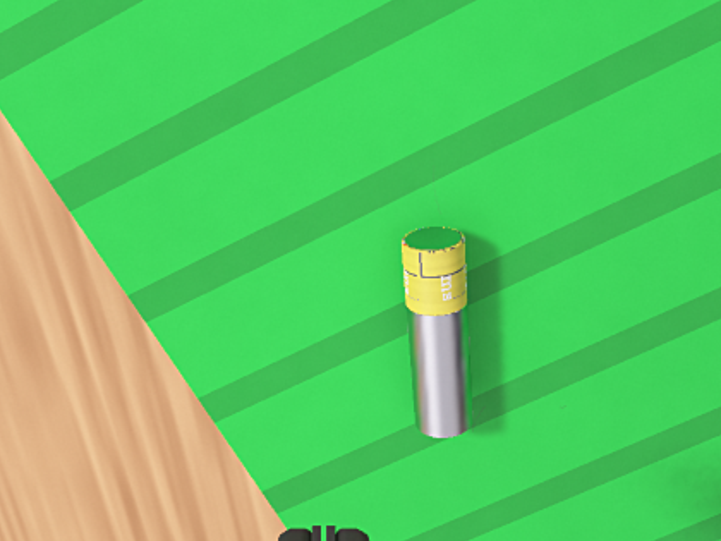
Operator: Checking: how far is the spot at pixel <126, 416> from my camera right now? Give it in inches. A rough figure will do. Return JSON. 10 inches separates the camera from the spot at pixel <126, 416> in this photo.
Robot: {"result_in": 10}
